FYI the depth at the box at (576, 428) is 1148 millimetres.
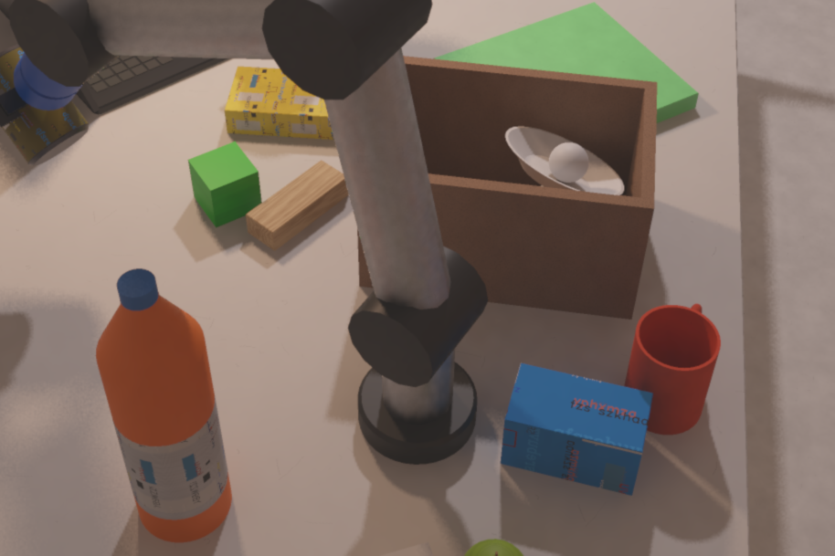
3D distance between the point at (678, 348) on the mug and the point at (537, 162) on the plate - 252 millimetres
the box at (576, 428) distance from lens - 1148 millimetres
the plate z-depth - 1350 millimetres
